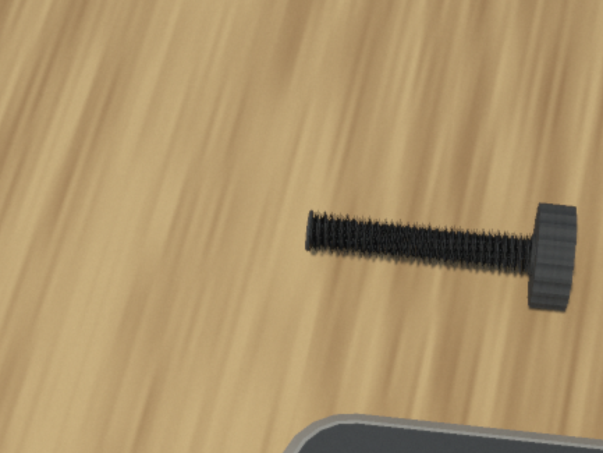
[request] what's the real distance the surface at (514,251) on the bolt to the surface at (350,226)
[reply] approximately 23 mm
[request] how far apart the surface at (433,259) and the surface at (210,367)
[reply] approximately 34 mm
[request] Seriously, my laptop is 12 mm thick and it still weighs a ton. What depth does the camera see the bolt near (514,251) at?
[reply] approximately 230 mm
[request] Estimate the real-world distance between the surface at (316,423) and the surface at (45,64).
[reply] approximately 73 mm
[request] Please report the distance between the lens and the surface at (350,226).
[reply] approximately 233 mm
